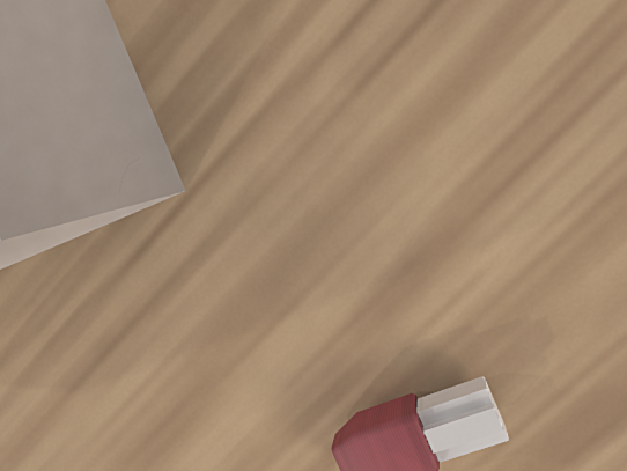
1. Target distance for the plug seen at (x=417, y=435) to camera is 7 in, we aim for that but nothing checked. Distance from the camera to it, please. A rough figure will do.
5 in
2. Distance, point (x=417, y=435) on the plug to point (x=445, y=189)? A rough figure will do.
2 in
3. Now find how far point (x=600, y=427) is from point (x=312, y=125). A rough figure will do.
3 in
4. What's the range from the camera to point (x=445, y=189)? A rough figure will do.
5 in
